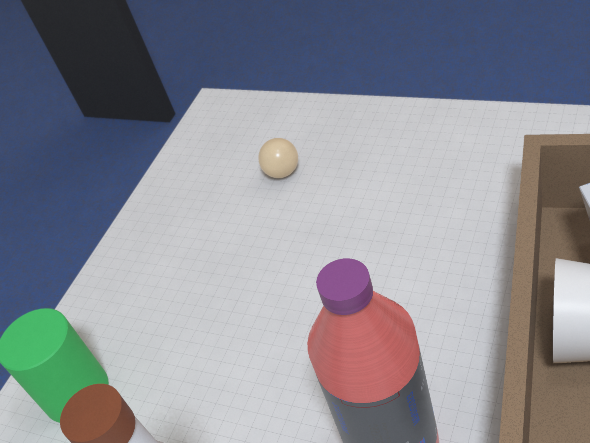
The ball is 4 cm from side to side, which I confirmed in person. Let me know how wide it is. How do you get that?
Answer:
Physical size ≈ 4.0 cm (from the question)
So the width is 4.0 cm.
